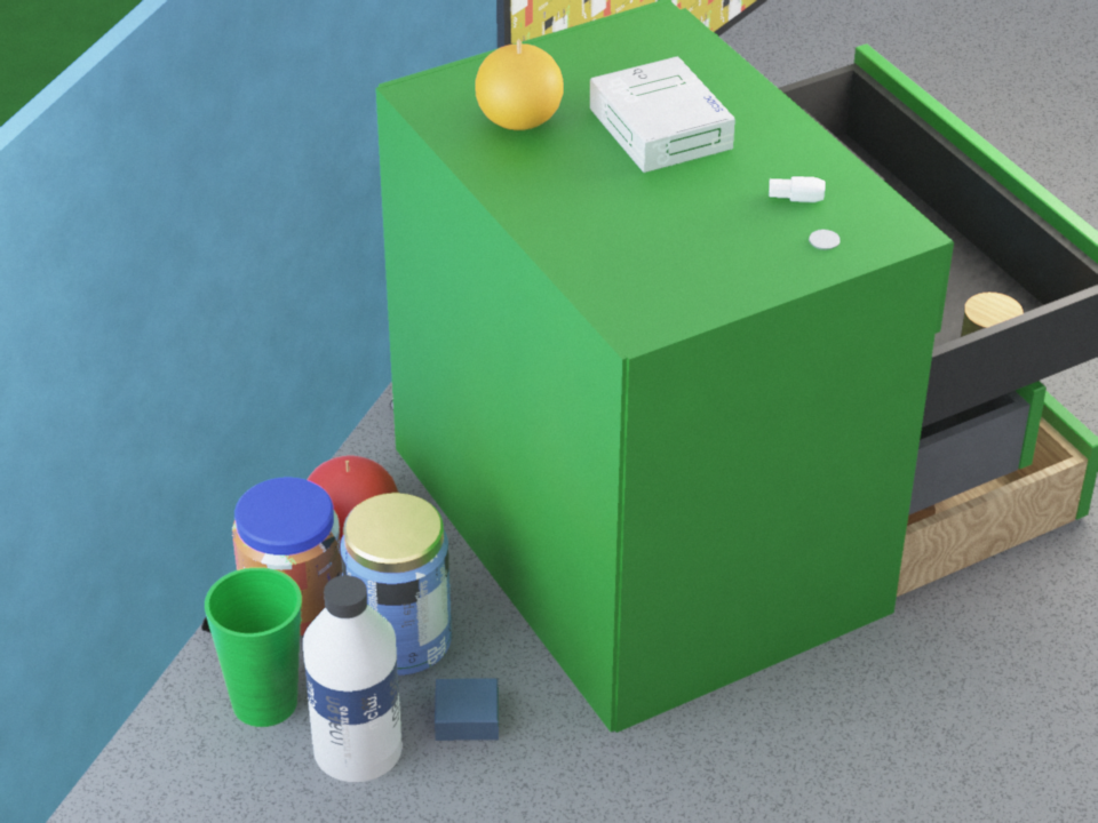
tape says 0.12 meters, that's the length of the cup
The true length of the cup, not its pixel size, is 0.12 meters.
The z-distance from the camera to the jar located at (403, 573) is 1.67 meters.
